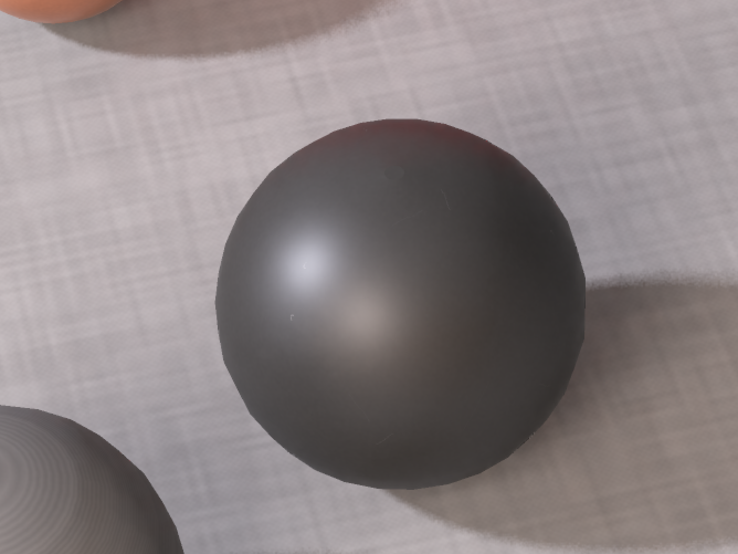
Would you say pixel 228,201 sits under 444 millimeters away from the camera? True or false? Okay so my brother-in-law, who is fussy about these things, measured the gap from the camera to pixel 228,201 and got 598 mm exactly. false
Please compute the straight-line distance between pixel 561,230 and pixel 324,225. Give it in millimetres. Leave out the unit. 39
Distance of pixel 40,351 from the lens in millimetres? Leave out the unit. 576
